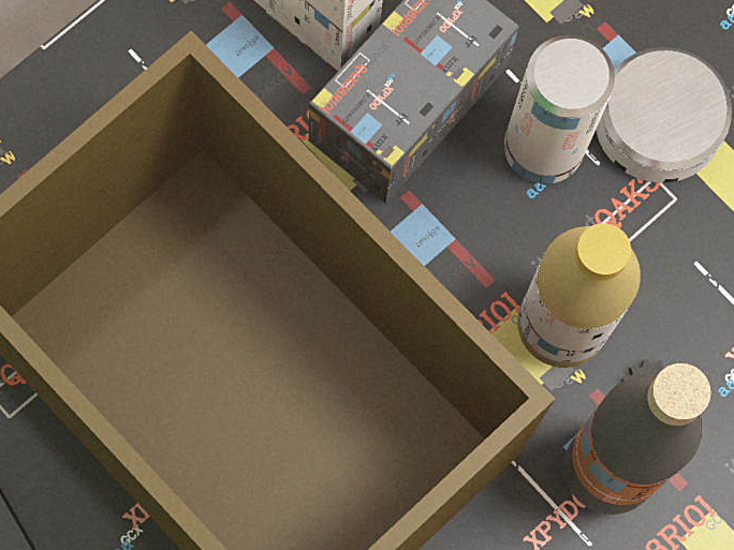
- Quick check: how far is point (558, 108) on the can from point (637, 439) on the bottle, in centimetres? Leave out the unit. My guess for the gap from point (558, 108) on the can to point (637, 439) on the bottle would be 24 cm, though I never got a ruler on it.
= 21.3
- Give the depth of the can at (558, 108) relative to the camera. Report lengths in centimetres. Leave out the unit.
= 115.9
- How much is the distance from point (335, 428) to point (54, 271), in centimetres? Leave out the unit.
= 20.8
